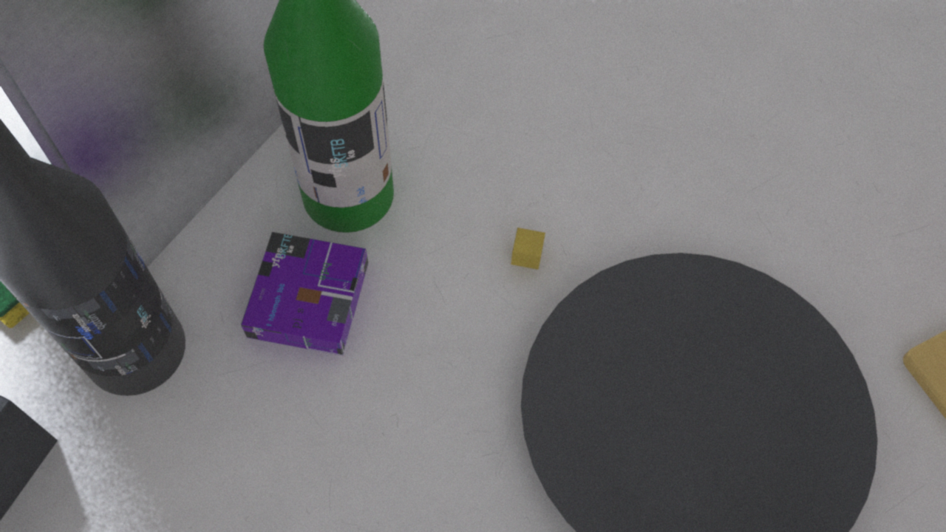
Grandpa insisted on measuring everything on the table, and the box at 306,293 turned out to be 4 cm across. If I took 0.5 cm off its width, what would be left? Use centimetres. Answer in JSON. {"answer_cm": 3.5}
